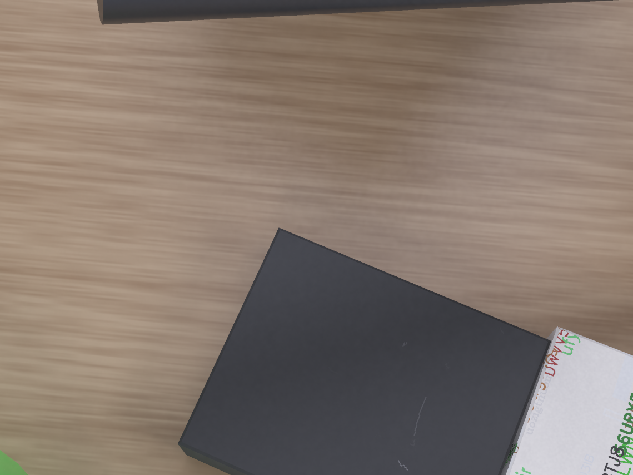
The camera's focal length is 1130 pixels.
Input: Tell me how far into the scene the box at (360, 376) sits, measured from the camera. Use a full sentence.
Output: The camera sees the box at (360, 376) at a depth of 31.1 cm.
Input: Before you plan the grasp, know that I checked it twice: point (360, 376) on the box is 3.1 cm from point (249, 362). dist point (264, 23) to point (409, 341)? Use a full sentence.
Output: The straight-line distance between point (264, 23) and point (409, 341) is 12.4 cm.
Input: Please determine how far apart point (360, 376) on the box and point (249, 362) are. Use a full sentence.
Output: In the real scene, point (360, 376) on the box and point (249, 362) are separated by 3.1 cm, point to point.
